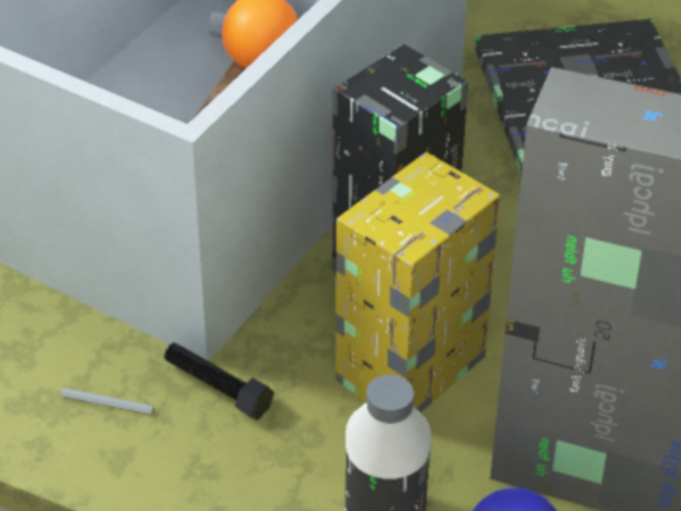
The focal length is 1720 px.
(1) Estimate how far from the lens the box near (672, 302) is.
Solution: 1.052 m
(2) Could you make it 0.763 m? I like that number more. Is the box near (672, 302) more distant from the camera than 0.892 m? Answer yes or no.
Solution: yes
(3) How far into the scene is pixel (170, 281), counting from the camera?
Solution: 1.262 m
